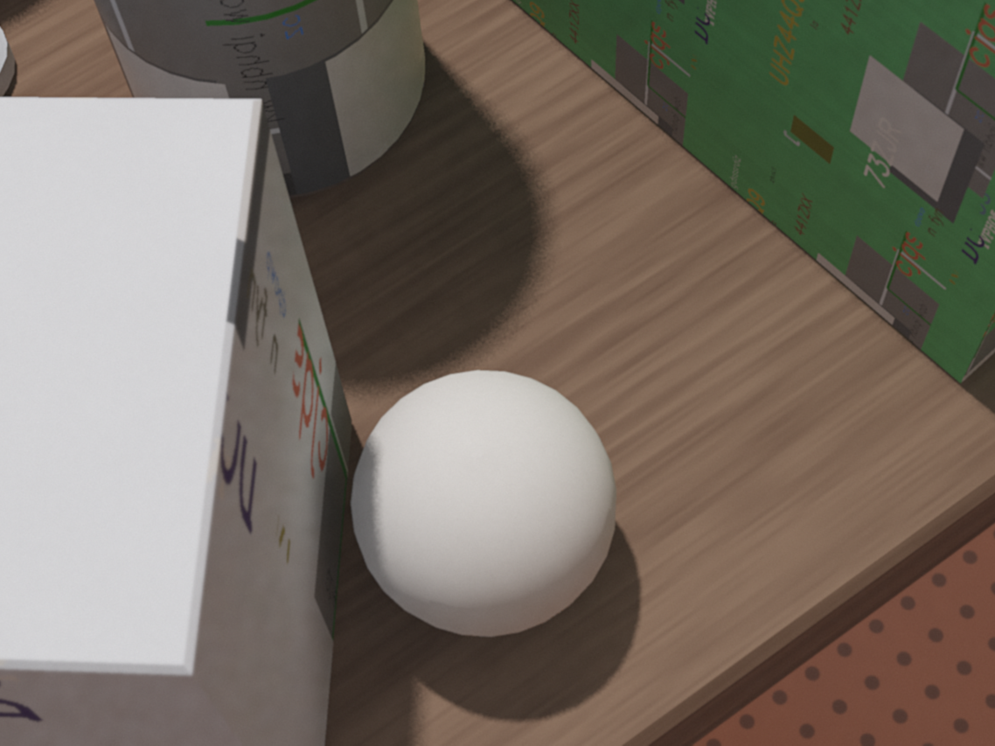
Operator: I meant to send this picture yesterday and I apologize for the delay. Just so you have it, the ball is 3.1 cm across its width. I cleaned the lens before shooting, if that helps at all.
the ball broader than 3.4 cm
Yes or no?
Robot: no
